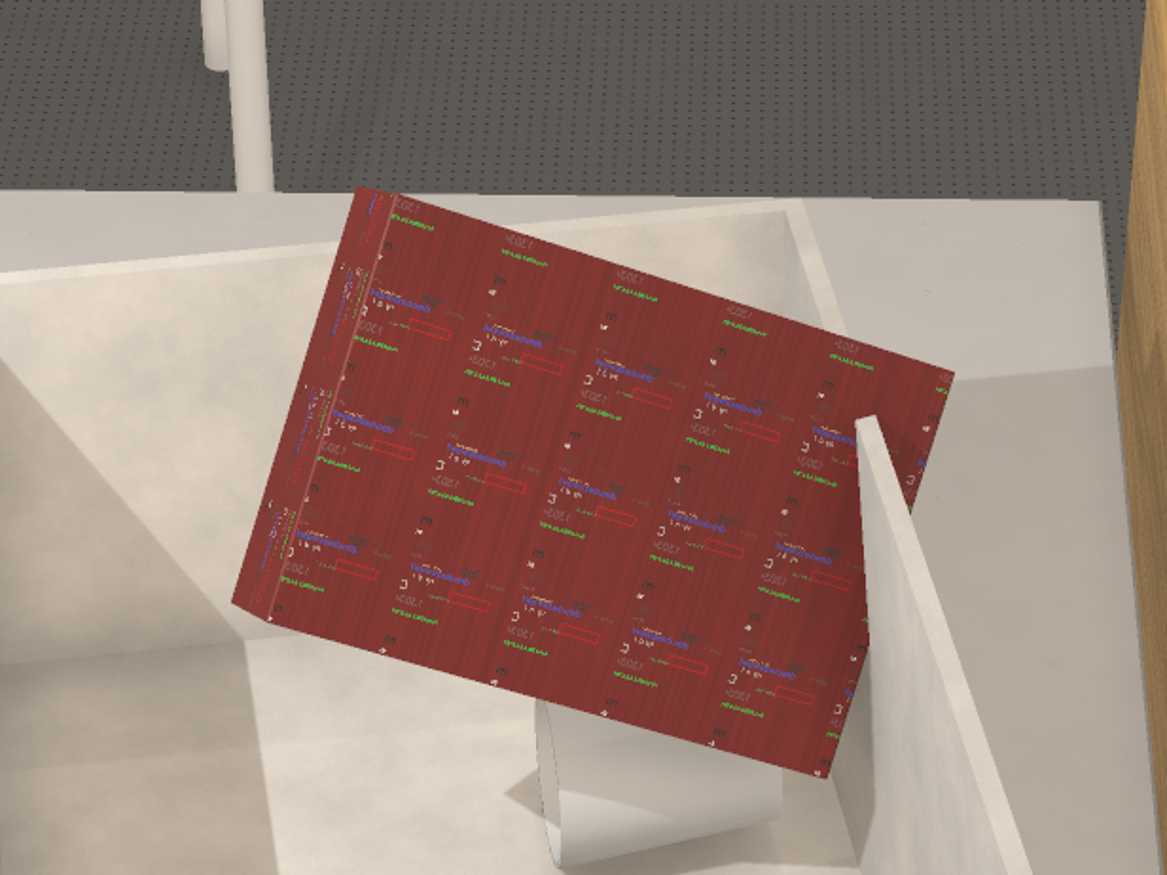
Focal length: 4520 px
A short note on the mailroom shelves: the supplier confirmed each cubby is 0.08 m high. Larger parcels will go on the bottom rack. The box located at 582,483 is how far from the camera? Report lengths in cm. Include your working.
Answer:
Physical size ≈ 25.8 cm
Edges: (294, 396), (864, 571)
Size in pixels = sqrt((864 - 294)^2 + (571 - 396)^2) = 596 px
Distance from the camera = focal length * physical size / size in pixels = 4520 * 25.8 / 596 = 195.7 cm
